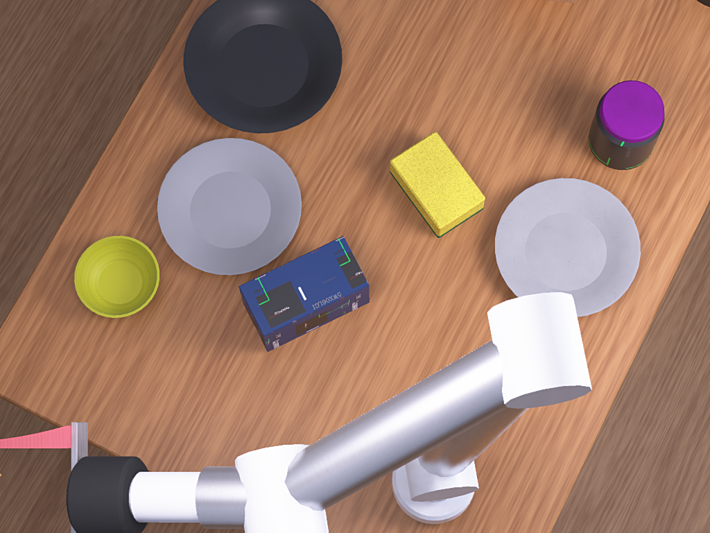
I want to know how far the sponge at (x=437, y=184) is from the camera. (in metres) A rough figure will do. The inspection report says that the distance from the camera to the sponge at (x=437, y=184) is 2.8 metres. 2.8 metres
